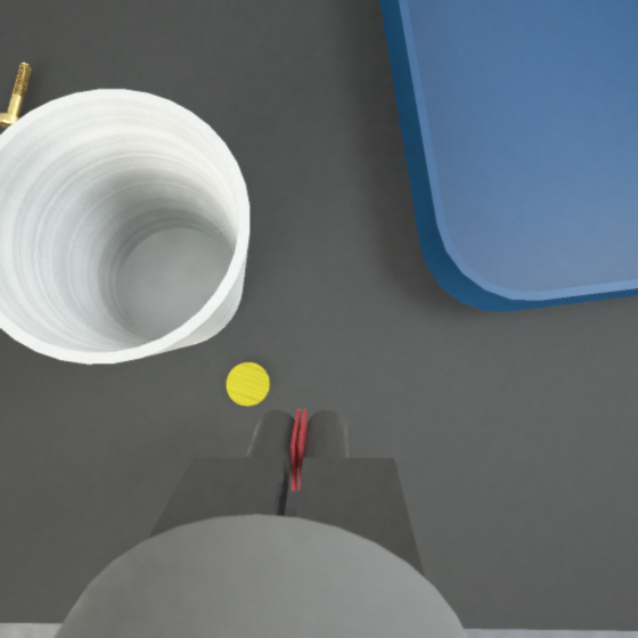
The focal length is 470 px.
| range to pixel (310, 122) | 0.23m. |
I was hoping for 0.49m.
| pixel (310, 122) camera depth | 0.23m. |
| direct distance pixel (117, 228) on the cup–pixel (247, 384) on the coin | 0.085m. |
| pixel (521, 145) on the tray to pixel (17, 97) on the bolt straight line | 0.238m. |
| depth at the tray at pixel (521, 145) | 0.229m. |
